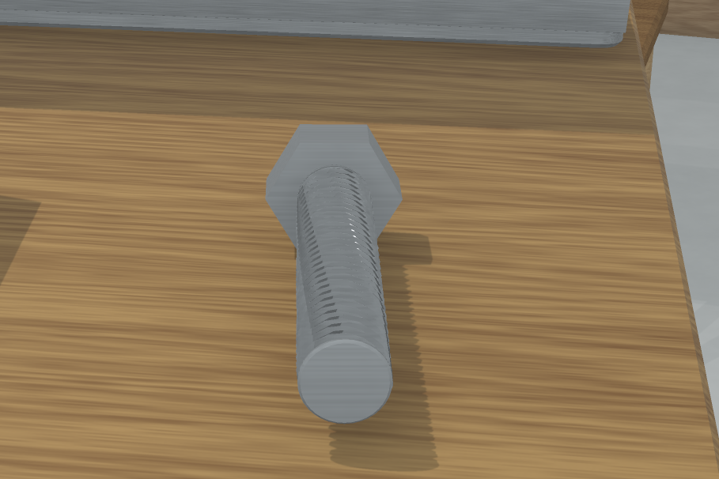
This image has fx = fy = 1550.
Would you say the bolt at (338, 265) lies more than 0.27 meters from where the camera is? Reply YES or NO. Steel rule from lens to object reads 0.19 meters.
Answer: NO
